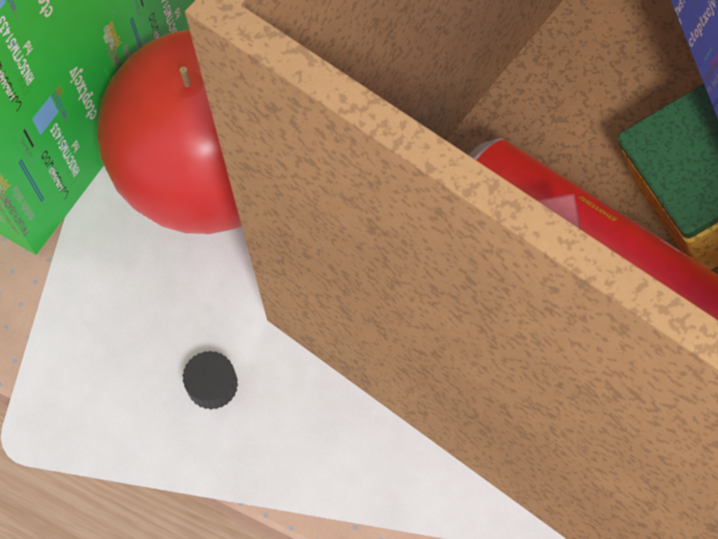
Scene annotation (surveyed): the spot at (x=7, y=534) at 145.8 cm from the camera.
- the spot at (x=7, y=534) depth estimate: 145.8 cm.
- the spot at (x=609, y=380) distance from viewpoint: 33.7 cm.
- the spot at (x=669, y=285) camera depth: 46.9 cm.
